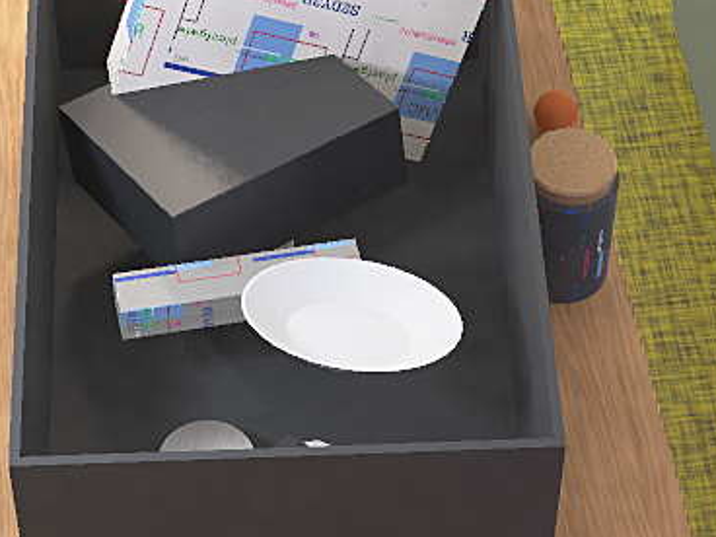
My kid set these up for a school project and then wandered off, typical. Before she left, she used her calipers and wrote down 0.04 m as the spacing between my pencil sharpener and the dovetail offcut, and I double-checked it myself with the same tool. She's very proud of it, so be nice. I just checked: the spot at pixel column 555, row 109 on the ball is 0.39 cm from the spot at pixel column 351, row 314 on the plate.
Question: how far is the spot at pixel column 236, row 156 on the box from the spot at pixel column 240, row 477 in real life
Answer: roughly 0.33 m

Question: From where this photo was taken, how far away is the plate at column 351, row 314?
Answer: roughly 2.08 m

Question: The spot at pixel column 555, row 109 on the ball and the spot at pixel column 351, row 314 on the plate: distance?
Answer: I think there's been a mix-up: it looks like 0.39 m, not 0.39 cm.

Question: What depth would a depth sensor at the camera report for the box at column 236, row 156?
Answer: roughly 2.14 m

